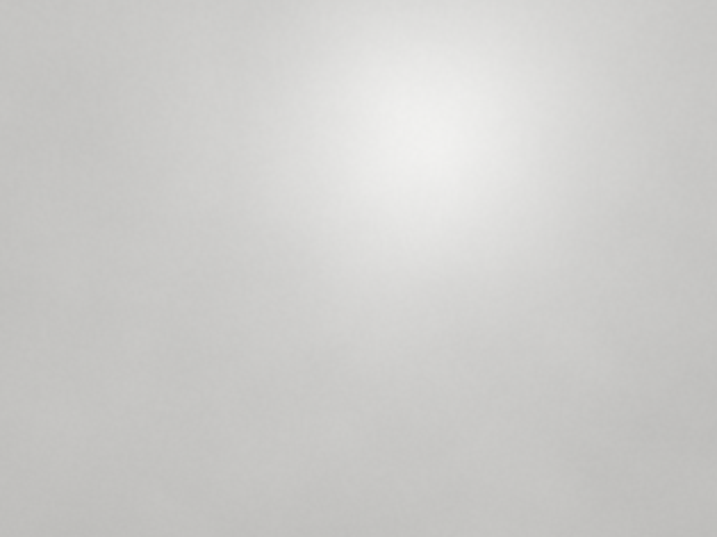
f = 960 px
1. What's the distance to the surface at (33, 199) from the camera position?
151 millimetres.
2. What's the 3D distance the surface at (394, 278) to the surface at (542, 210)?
25 millimetres.
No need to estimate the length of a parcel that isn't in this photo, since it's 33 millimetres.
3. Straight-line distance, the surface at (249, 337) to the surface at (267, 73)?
41 millimetres.
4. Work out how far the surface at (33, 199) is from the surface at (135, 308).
23 millimetres.
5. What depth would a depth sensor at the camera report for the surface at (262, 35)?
143 millimetres.
